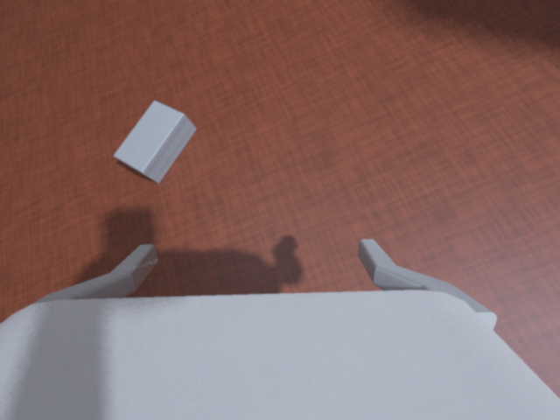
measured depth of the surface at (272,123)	25.1 cm
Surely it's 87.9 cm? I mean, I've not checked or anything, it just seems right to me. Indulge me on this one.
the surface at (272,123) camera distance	25.1 cm
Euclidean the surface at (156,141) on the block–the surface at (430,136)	23.9 cm
